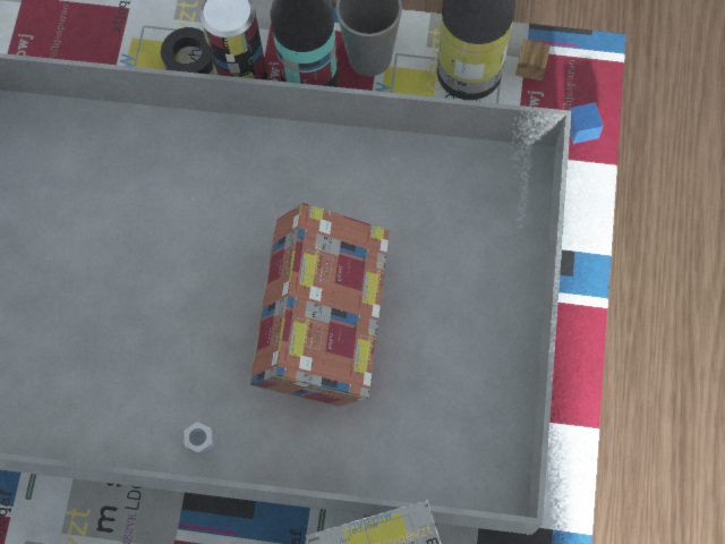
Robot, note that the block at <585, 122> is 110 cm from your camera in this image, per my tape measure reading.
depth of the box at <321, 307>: 98.6 cm
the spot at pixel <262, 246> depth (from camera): 108.9 cm
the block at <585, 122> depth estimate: 110 cm
